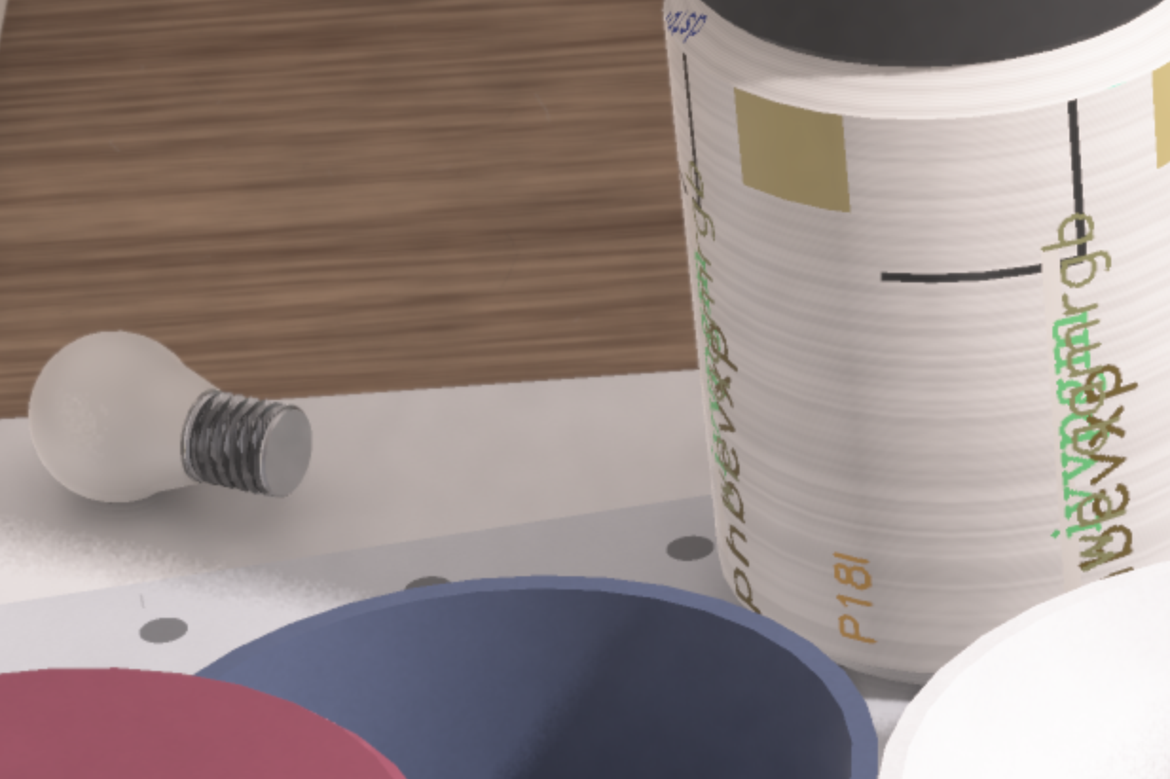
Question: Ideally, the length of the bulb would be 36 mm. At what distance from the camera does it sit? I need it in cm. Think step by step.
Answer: True size ≈ 4.1 cm
Endpoints: (29, 416), (306, 416)
Apparent size = 306 − 29 = 277 px
Focal length ≈ 6900 px
Distance from the camera = focal length × true size ÷ apparent size = 6900 × 4.1 ÷ 277 = 102.1 cm
